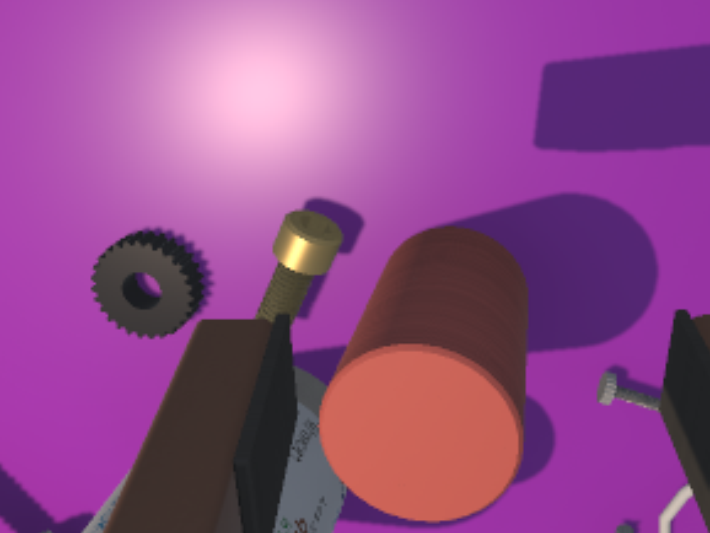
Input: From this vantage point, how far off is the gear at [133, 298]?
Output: About 0.25 m
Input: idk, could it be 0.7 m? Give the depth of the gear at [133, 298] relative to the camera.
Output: About 0.25 m
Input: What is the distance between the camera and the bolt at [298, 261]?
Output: About 0.22 m
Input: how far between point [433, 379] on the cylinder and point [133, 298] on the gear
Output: About 0.13 m
